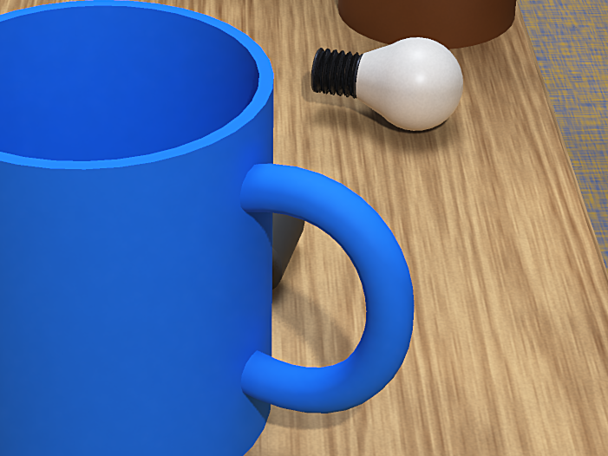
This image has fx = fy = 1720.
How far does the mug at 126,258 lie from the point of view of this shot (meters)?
0.337 metres
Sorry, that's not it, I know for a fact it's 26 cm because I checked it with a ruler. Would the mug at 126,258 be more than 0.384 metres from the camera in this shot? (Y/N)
N
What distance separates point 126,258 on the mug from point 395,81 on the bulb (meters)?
0.136 metres
